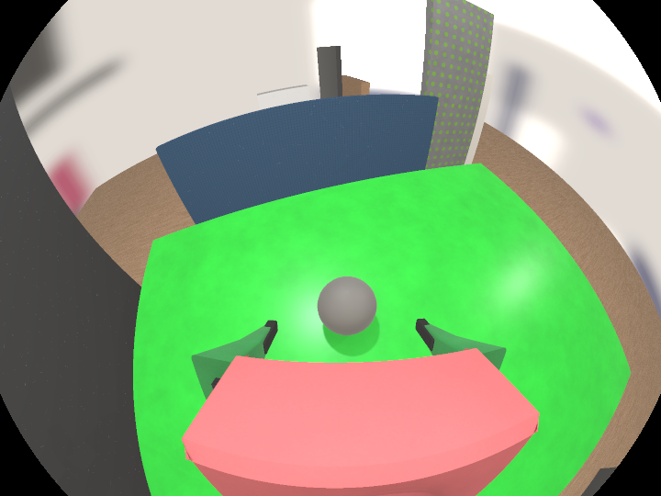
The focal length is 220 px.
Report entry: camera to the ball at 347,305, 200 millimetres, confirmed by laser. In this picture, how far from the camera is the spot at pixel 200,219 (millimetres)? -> 623 millimetres.
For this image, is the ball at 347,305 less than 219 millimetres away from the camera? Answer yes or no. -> Yes.
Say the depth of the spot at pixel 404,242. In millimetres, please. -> 320 millimetres.
